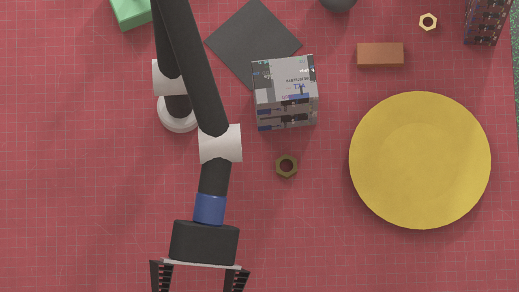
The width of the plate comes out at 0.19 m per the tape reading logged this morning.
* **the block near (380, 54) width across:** 0.03 m
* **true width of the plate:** 0.19 m
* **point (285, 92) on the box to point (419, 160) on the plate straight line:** 0.24 m
